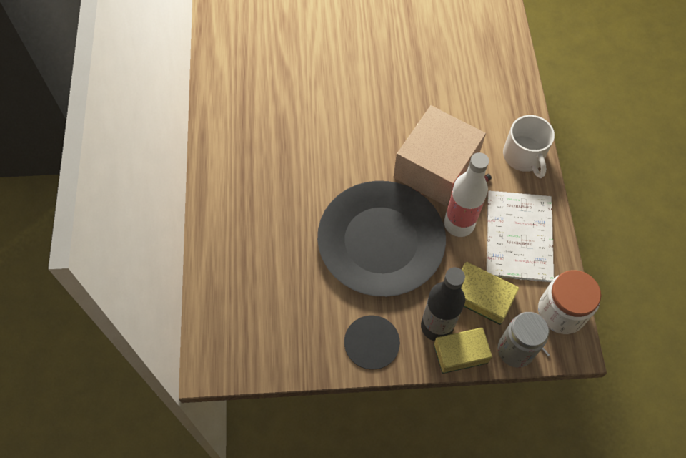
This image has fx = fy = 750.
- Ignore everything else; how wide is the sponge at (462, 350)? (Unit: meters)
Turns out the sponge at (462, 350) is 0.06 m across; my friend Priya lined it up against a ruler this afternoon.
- 0.06 m
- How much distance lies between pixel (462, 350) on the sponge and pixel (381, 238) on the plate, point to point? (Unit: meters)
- 0.26 m
